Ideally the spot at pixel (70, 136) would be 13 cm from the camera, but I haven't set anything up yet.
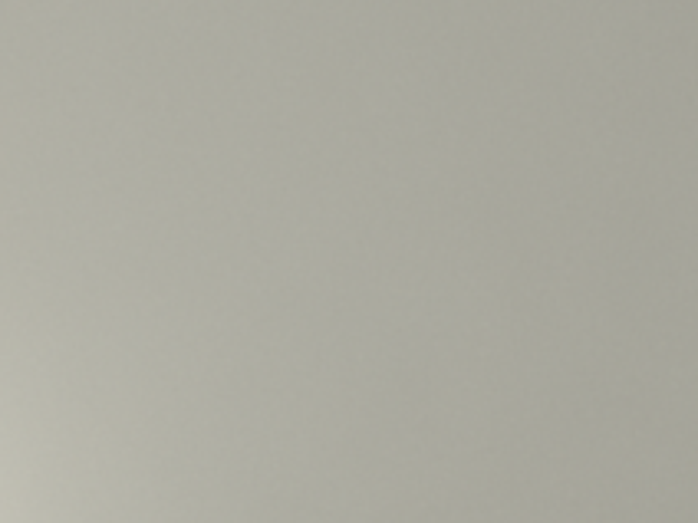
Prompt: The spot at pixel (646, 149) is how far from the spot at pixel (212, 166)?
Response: around 5.8 cm

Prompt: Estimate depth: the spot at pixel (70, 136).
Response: around 15.2 cm

